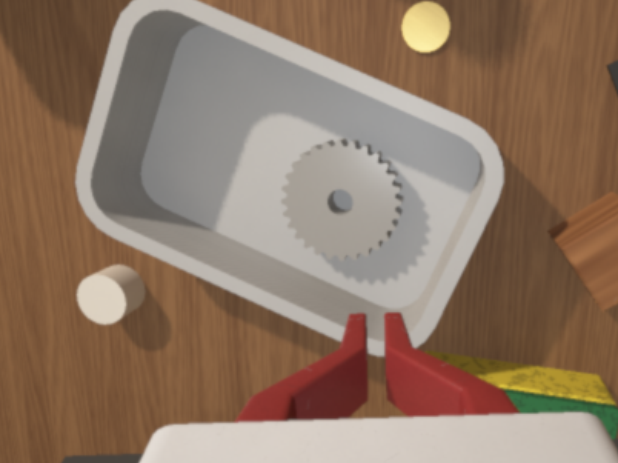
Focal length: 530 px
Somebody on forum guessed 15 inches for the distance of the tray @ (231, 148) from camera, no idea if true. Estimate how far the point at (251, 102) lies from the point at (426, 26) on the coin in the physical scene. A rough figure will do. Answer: about 4 inches
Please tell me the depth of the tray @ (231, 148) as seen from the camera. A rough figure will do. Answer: about 11 inches
